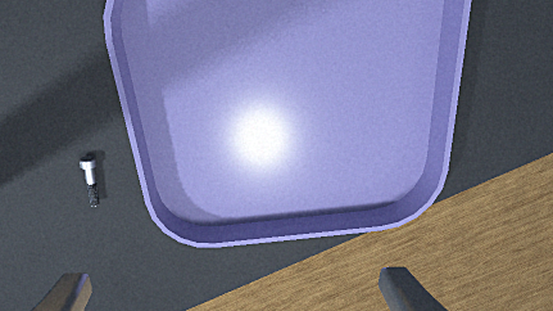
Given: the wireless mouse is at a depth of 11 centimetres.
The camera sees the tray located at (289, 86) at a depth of 36.3 centimetres.
